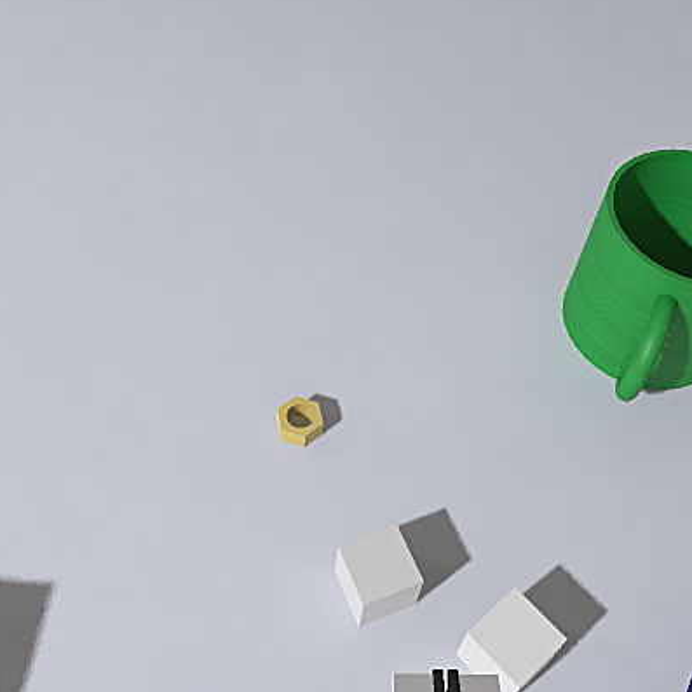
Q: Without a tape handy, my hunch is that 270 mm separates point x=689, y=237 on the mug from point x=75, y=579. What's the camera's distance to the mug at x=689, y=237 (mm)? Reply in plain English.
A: The distance from the camera to the mug at x=689, y=237 is 476 mm.
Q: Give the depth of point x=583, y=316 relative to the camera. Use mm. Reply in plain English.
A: Along the camera's viewing axis, point x=583, y=316 is 452 mm out.
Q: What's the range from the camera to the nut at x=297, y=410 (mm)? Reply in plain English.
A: The scene depth at the nut at x=297, y=410 is 430 mm.
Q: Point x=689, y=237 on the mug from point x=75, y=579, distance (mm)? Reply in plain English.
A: Point x=689, y=237 on the mug and point x=75, y=579 are 345 mm apart.
